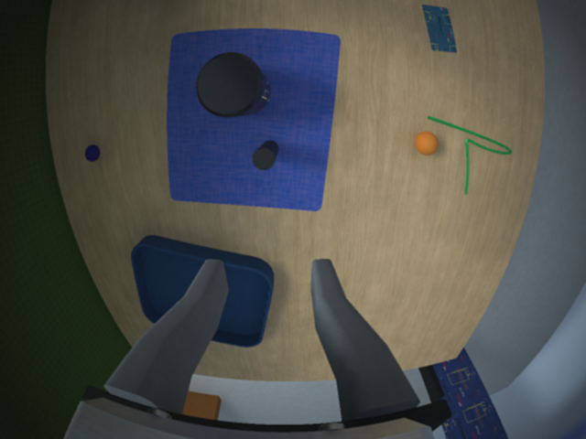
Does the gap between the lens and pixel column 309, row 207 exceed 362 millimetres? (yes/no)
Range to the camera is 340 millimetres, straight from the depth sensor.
No.
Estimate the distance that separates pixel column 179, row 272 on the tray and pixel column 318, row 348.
323 millimetres
